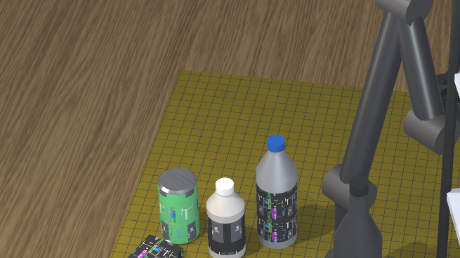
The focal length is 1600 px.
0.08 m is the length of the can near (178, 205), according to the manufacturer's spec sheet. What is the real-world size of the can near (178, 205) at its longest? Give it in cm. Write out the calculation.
Real size = 8.0 cm (your figure)
Answer: 8.0 cm
